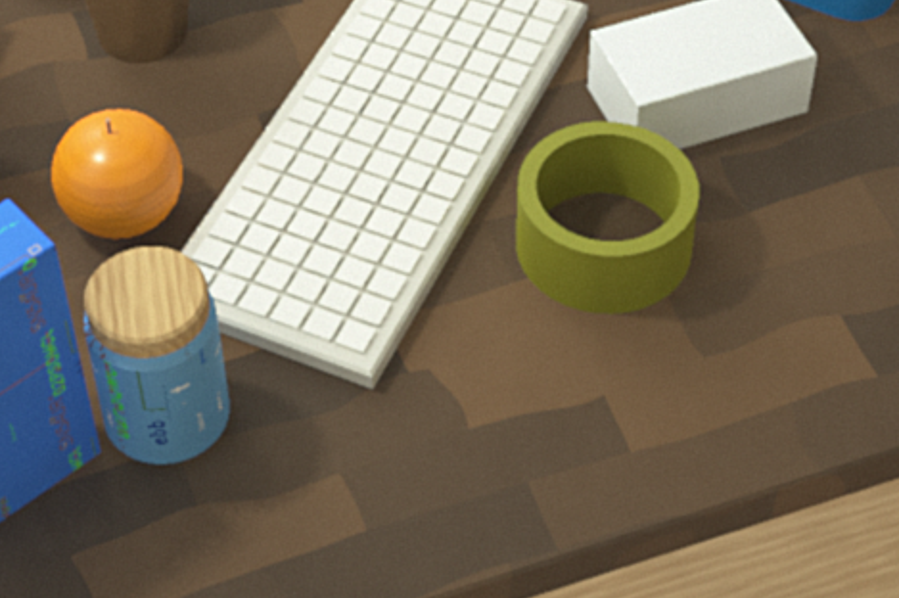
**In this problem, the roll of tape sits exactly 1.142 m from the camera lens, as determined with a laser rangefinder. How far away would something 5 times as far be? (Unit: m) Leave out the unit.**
5.71

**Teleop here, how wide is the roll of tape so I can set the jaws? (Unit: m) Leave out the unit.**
0.091

